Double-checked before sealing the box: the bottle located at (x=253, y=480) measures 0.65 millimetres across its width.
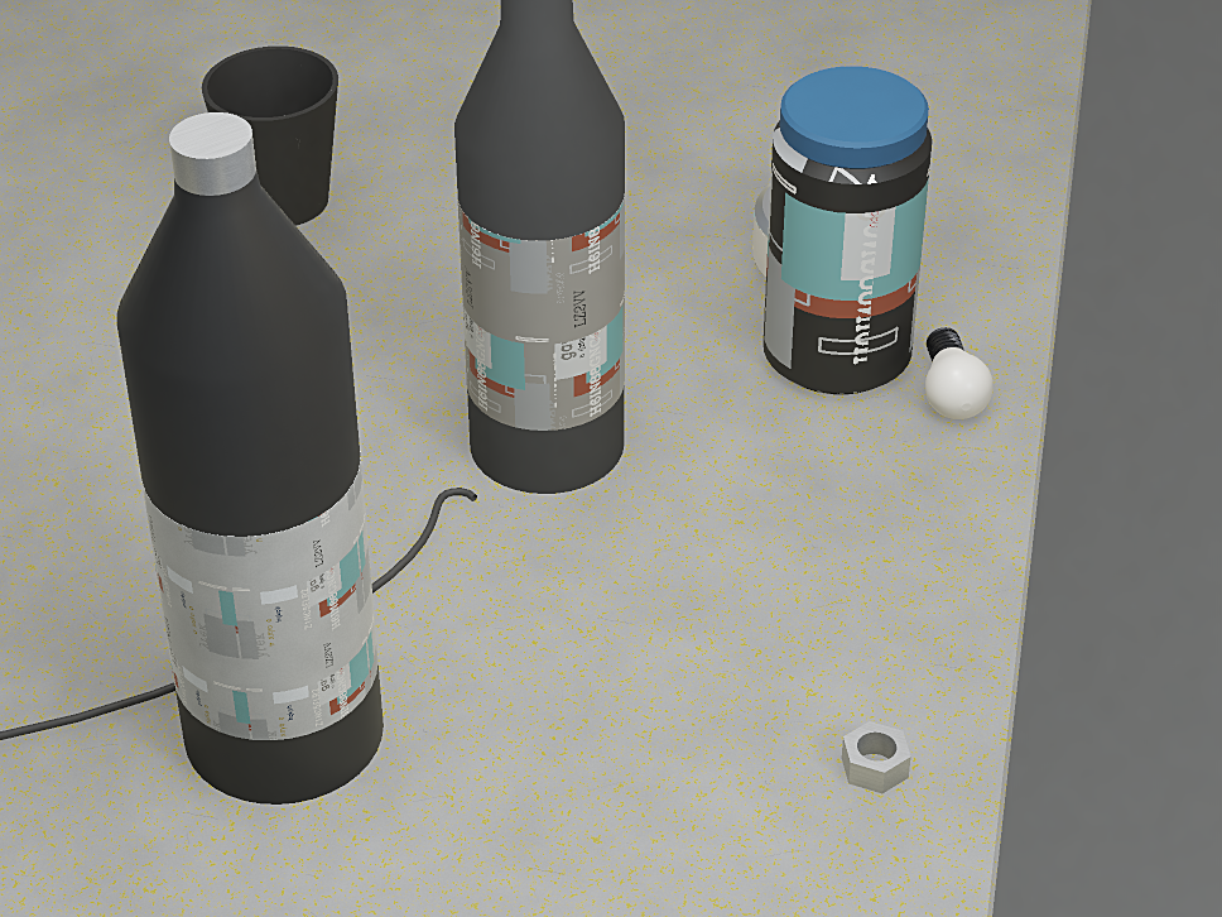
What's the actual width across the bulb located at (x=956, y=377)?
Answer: Approximately 29 millimetres.
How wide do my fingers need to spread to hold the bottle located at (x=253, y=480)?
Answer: It looks closer to 85 millimetres, so I'd double-check that 0.65 millimetres.
